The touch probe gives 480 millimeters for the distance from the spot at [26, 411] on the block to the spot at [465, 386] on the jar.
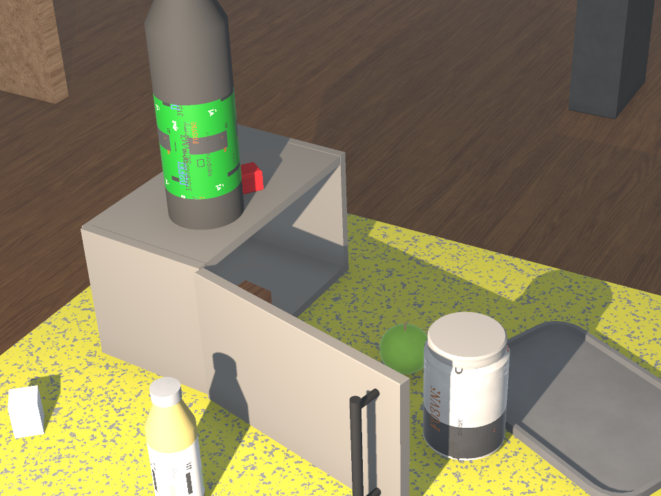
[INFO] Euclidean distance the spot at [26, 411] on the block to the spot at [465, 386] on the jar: 480 millimeters
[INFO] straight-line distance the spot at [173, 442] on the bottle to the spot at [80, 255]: 2043 millimeters
